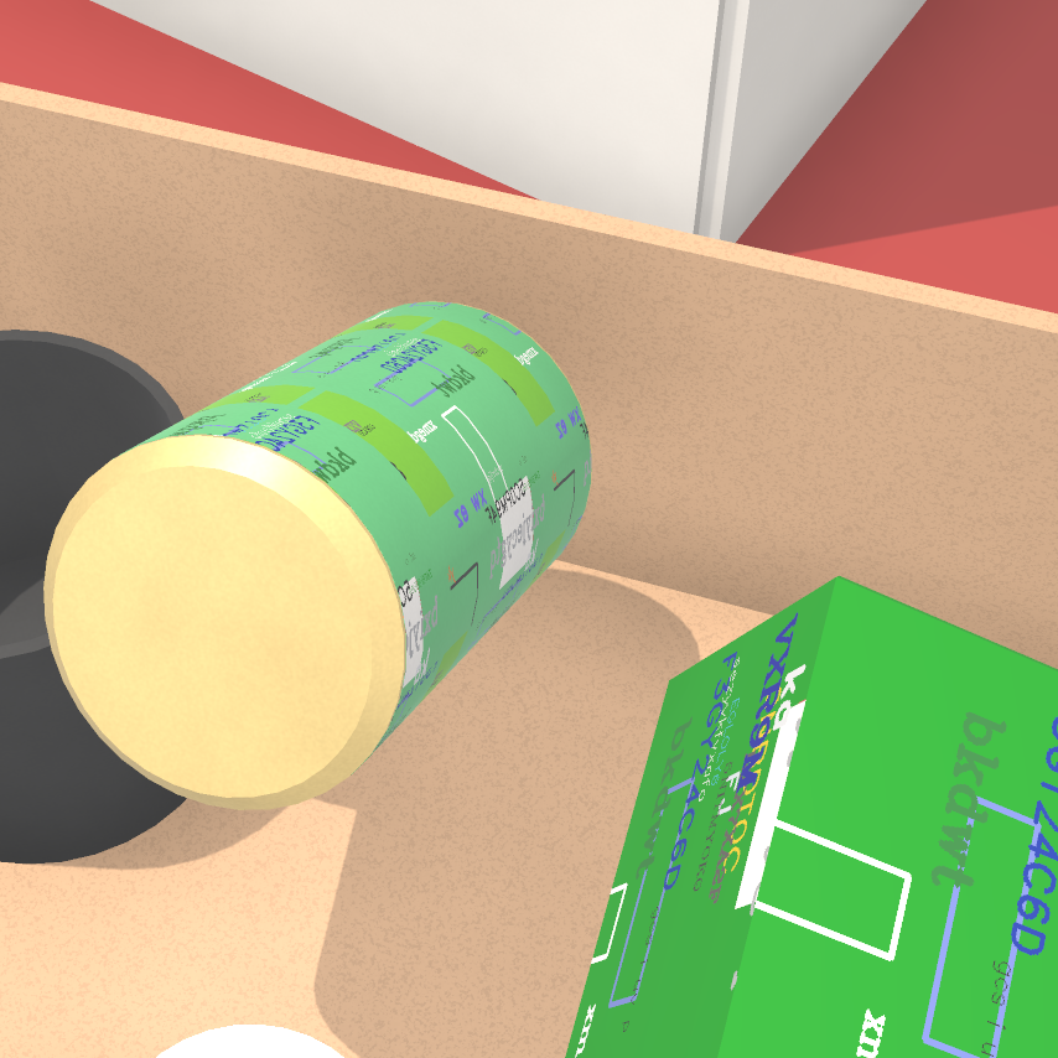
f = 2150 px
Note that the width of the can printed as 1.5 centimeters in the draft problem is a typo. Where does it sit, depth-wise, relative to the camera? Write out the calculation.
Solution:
True size ≈ 6.4 cm
Opposite edges: (238, 389), (414, 709)
Apparent size = sqrt((414 - 238)^2 + (709 - 389)^2) = 365 px
Distance from the camera = focal length * true size / apparent size = 2150 * 6.4 / 365 = 37.7 cm
